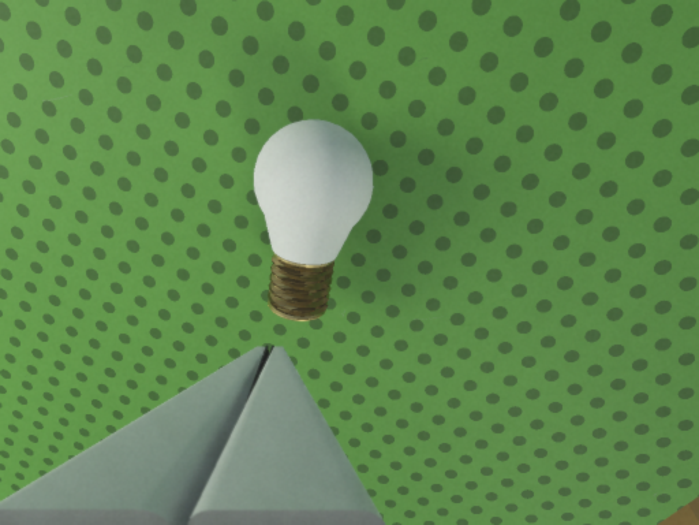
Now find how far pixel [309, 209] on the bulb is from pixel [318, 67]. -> 6.2 cm
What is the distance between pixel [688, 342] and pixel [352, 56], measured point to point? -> 18.8 cm
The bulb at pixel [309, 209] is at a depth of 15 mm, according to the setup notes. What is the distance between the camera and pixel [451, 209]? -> 18.8 cm
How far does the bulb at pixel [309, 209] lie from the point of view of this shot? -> Roughly 15 cm. The 15 mm figure must have the wrong number or unit.
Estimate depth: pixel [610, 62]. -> 15.9 cm
